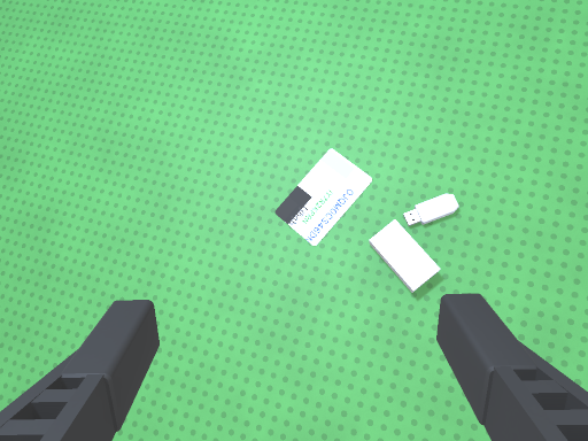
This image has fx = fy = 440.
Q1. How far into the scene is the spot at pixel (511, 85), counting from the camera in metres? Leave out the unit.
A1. 0.415

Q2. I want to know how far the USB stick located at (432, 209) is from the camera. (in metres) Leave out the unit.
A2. 0.39

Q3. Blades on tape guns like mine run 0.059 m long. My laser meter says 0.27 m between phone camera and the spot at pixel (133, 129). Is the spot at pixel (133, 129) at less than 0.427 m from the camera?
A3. yes

